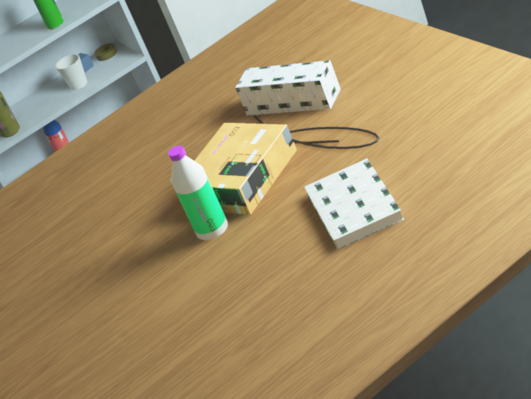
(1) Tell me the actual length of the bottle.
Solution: Somewhere around 20 centimetres.
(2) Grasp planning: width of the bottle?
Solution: About 6 centimetres across.
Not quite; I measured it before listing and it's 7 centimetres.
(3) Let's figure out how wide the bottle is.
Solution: 7 centimetres wide.
